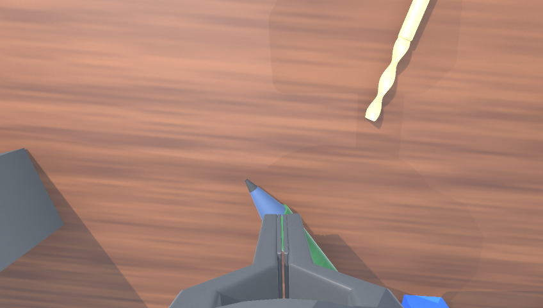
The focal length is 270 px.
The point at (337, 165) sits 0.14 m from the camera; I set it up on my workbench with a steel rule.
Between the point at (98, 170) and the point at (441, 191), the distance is 0.181 m.
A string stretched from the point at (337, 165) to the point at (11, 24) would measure 0.167 m.
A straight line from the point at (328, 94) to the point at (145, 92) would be 0.088 m long.
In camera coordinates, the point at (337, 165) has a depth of 0.14 m.
